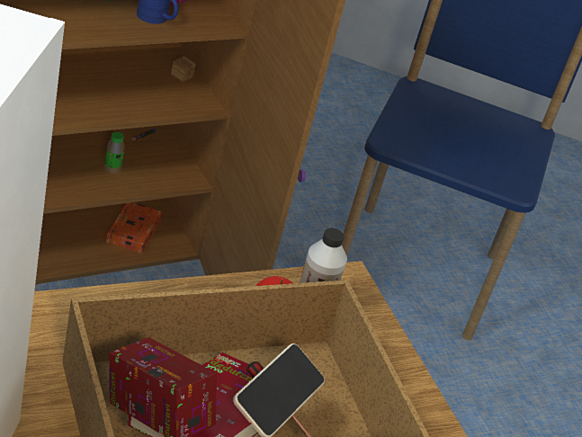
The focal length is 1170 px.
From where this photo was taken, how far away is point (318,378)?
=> 1.57 m.
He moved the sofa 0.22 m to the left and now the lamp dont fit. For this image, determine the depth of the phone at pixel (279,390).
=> 1.52 m.
